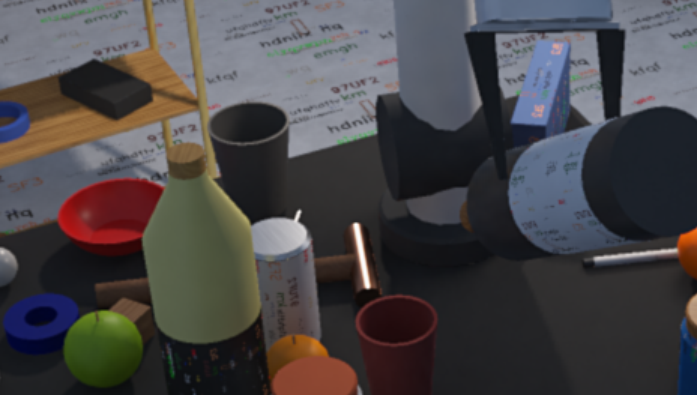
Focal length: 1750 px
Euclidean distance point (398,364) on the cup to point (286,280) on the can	15 centimeters.
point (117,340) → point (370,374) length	24 centimeters.
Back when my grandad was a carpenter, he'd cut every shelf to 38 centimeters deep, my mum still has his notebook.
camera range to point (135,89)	301 centimeters.
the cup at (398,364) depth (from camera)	150 centimeters.
